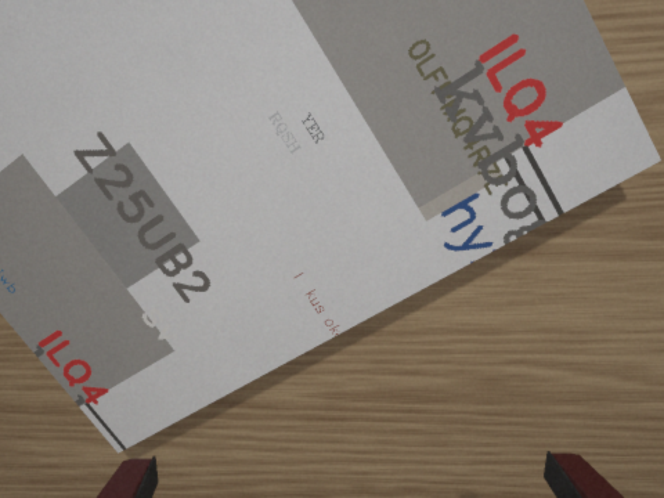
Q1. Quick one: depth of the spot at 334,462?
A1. Depth: 0.214 meters.

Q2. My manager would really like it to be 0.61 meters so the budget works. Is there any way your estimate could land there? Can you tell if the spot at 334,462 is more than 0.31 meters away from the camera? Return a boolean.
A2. false

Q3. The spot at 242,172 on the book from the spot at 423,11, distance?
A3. Straight line: 0.072 meters.

